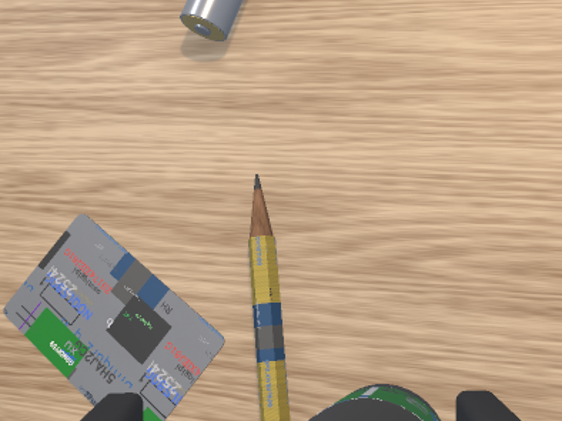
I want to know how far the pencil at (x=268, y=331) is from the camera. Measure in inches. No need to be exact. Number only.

8

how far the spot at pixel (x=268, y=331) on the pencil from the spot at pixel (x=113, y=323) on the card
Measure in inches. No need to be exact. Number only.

3

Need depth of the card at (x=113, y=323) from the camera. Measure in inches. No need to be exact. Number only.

10

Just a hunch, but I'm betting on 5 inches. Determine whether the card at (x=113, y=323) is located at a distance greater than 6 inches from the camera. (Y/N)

Y

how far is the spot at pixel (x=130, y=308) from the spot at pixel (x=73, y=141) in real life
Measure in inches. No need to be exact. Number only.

3

